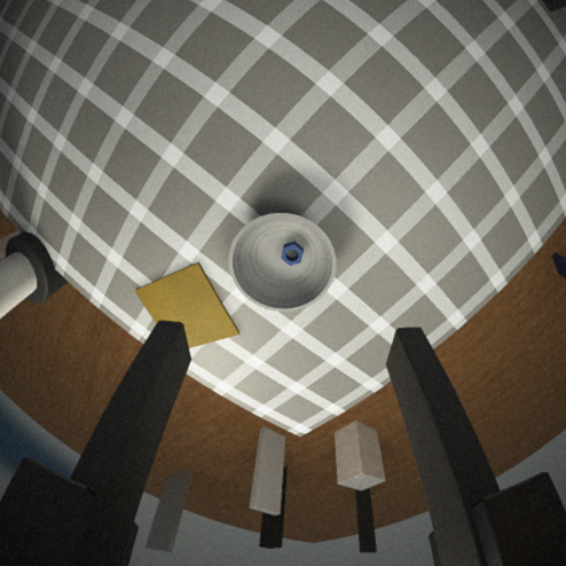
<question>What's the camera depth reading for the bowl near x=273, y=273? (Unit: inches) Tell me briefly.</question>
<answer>Along the camera's viewing axis, the bowl near x=273, y=273 is 9.5 inches out.</answer>
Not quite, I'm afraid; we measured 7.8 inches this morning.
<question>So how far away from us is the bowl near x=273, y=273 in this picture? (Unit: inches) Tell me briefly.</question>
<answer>The bowl near x=273, y=273 has a depth from the camera of 7.8 inches.</answer>
